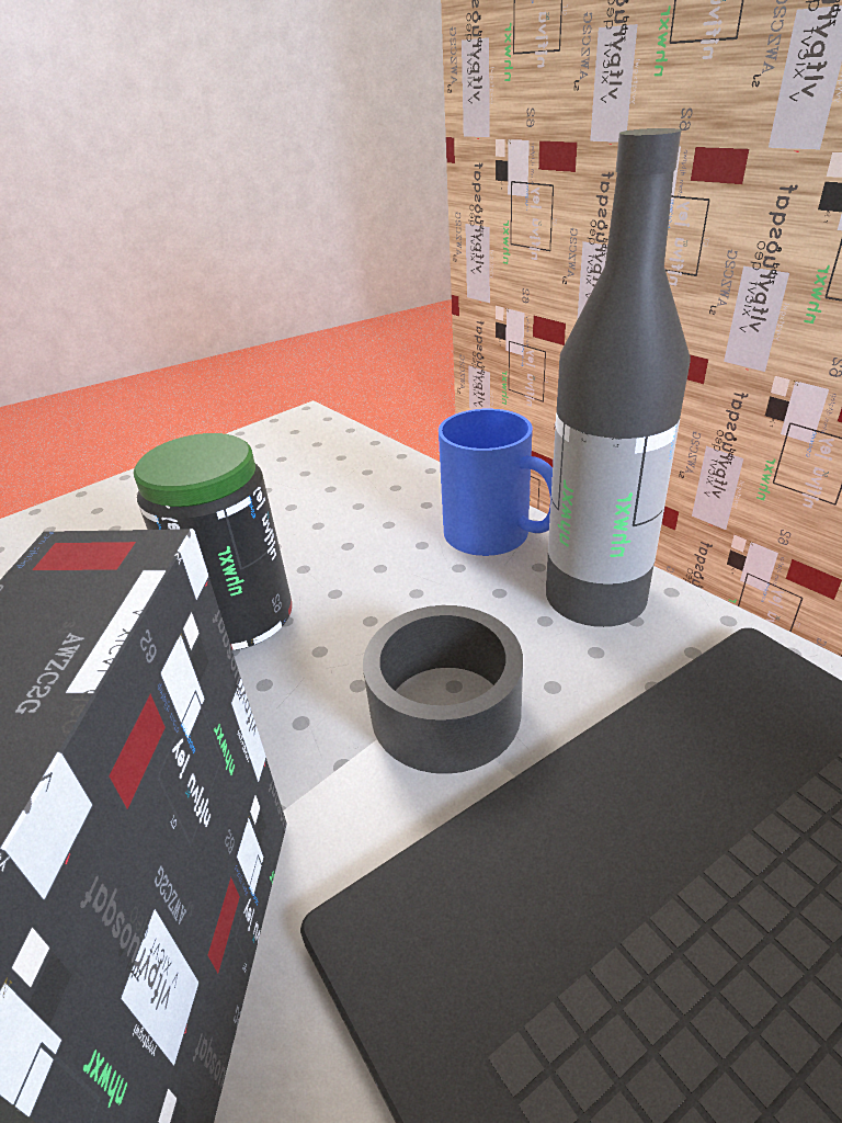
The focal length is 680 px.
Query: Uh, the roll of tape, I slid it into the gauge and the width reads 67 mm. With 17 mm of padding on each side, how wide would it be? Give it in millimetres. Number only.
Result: 101
